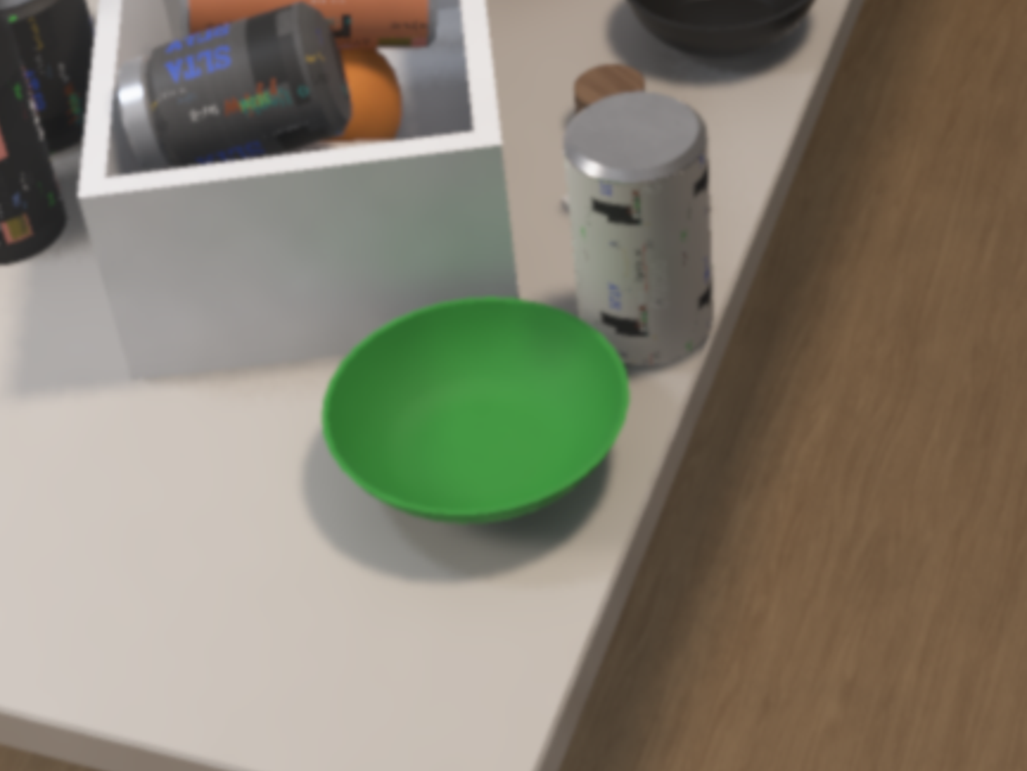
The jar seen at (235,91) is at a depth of 104.6 cm.
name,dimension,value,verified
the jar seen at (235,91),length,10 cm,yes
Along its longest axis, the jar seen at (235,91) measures 10 cm.
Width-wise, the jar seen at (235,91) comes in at 5.8 cm.
